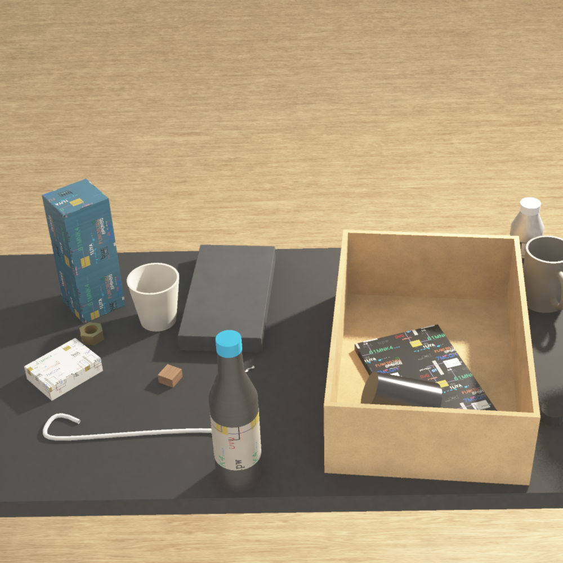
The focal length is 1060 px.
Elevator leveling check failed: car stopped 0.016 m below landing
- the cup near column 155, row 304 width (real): 0.07 m
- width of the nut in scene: 0.03 m
